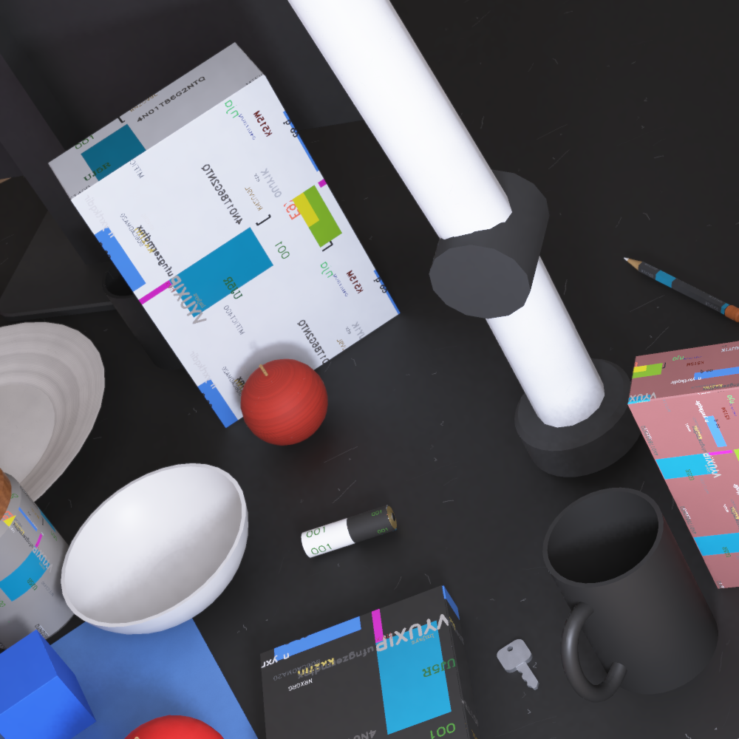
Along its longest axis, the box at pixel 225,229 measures 0.25 m.
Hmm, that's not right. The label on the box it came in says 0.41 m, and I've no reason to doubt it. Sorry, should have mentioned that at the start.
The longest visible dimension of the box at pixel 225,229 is 0.41 m.
